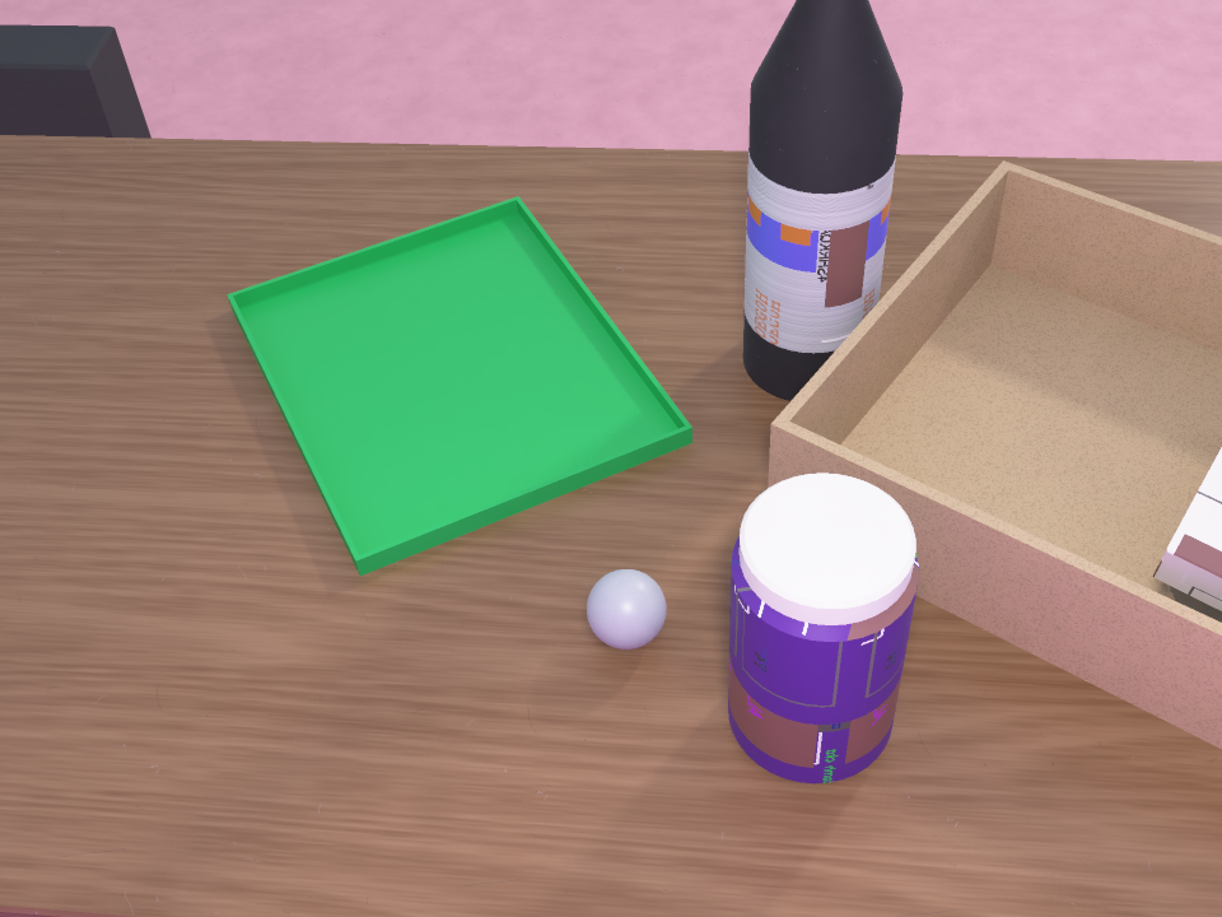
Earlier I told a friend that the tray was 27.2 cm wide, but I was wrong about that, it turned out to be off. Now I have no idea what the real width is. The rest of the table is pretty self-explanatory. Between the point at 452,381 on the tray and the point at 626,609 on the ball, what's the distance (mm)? 223 mm
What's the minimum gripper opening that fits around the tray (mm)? 201 mm
